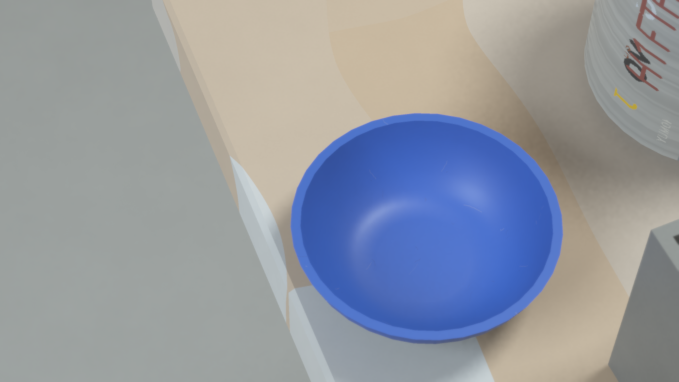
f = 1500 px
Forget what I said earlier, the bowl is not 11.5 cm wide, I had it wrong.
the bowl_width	8.2 cm.
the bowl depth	48.2 cm.
